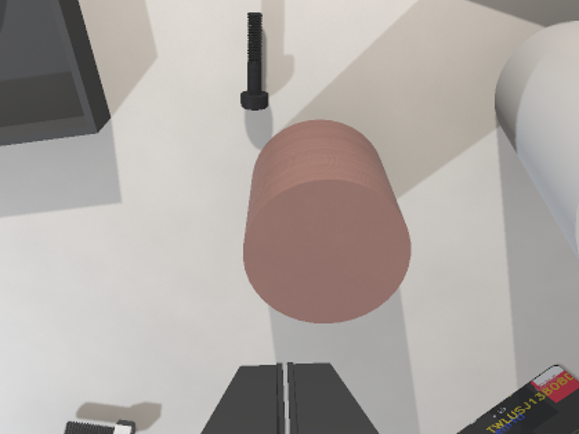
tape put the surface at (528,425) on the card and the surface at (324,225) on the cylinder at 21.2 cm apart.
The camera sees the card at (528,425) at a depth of 32.9 cm.
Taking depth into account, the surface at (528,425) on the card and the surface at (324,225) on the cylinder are 21.2 cm apart.
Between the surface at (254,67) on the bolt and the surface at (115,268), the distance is 12.3 cm.
